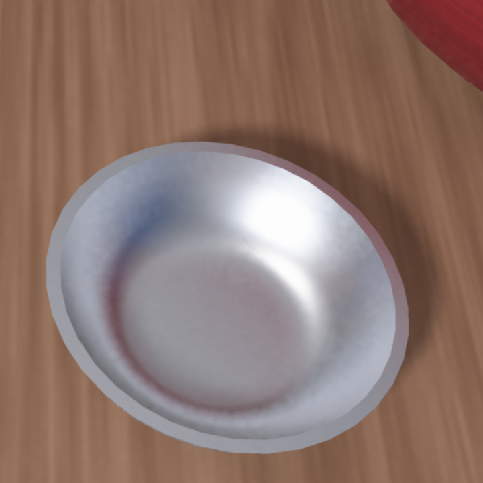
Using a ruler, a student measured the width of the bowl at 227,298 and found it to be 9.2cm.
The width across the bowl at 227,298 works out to 9.2cm.
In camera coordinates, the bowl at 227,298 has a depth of 32.4cm.
